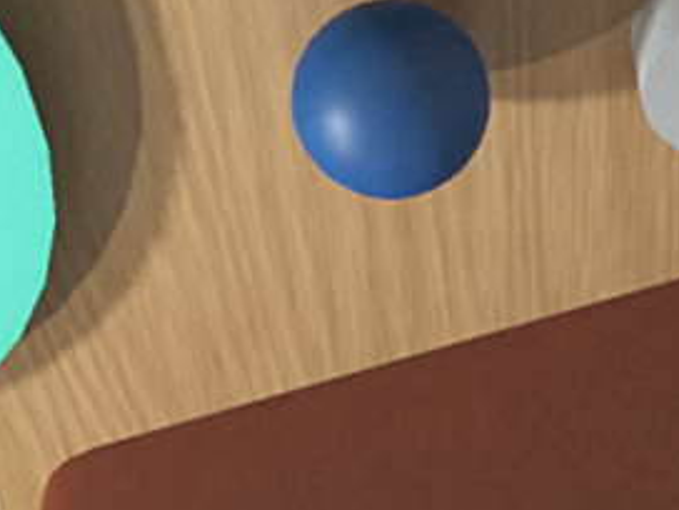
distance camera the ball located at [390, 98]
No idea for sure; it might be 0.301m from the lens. Its depth is about 0.302m.
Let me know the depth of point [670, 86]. I'd estimate 0.32m.
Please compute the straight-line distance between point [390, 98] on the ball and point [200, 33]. The distance is about 0.058m.
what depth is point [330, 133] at I'd say 0.309m.
